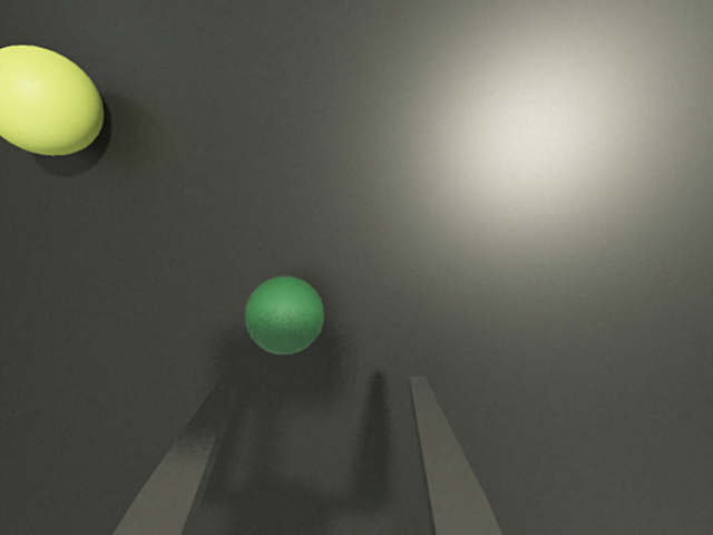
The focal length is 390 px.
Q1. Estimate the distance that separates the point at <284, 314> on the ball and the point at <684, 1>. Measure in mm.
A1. 252

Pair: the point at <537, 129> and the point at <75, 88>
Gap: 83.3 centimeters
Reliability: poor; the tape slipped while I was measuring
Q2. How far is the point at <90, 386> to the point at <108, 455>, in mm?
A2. 49

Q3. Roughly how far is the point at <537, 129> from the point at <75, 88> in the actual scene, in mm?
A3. 250

